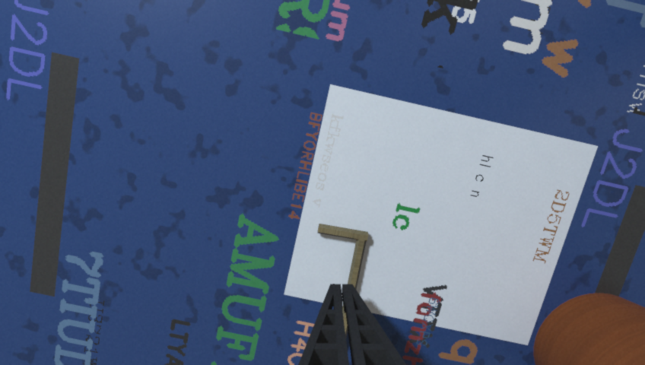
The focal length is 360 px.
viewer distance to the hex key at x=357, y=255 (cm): 16.7
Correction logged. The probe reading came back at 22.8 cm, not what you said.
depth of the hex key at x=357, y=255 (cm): 22.8
